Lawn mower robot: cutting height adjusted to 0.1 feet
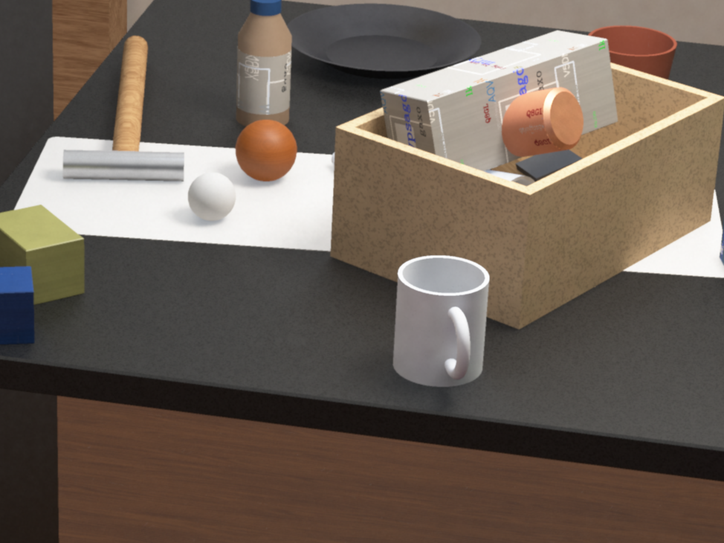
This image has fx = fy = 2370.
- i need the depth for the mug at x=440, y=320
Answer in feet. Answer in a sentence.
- That's 5.9 feet.
